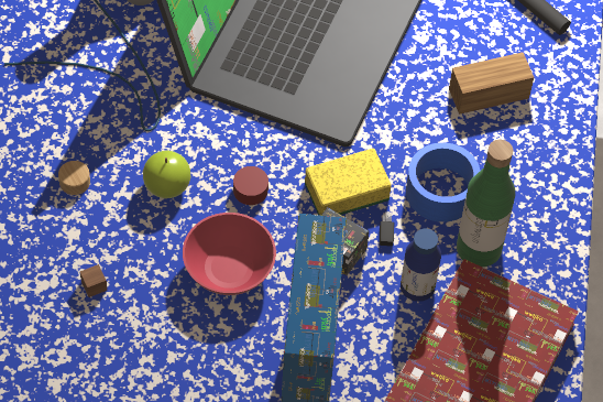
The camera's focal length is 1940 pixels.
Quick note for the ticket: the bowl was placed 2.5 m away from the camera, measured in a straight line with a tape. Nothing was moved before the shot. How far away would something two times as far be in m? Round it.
5

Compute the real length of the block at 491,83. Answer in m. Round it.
0.1

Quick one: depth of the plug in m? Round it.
2.5

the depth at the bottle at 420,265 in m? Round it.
2.4

